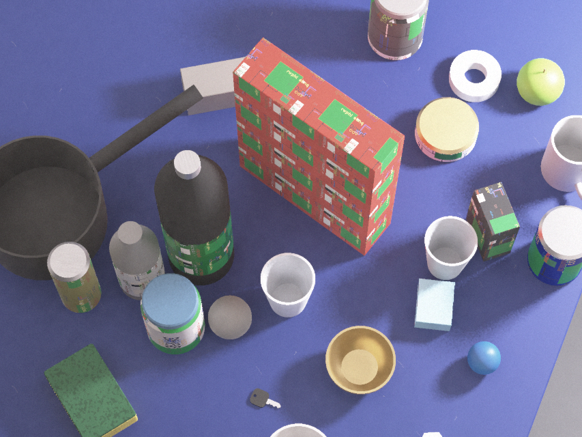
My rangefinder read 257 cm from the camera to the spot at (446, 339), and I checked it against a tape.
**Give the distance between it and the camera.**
The depth is 257 cm.

